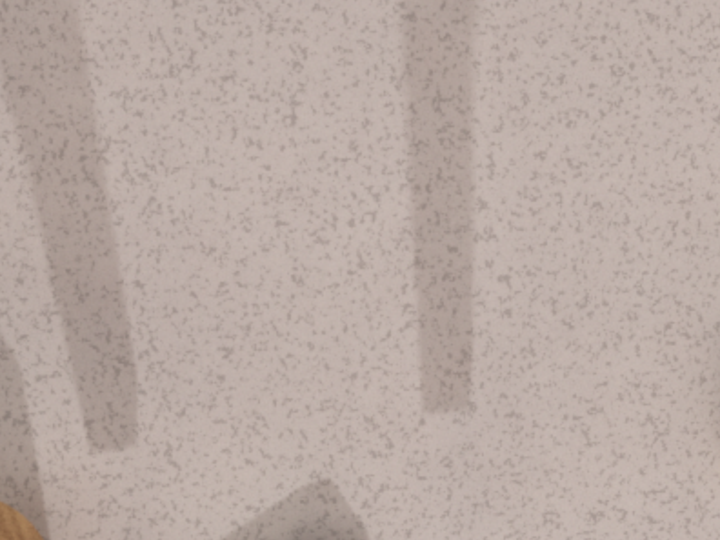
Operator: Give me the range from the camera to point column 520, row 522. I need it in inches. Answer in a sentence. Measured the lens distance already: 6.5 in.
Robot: Seen from the camera, point column 520, row 522 lies at a depth of 6.5 in.
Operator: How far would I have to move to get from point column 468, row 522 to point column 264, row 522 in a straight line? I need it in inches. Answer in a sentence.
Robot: The straight-line distance between point column 468, row 522 and point column 264, row 522 is 1.7 in.
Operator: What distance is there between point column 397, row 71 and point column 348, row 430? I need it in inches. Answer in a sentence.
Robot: A straight line from point column 397, row 71 to point column 348, row 430 would be 2.9 in long.
